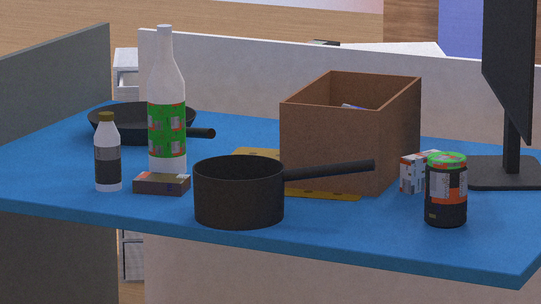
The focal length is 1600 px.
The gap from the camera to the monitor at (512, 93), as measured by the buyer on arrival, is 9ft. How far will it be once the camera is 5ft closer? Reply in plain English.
It works out to 4ft.
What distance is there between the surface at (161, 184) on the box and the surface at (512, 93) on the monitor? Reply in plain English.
Taking depth into account, the surface at (161, 184) on the box and the surface at (512, 93) on the monitor are 2.1ft apart.
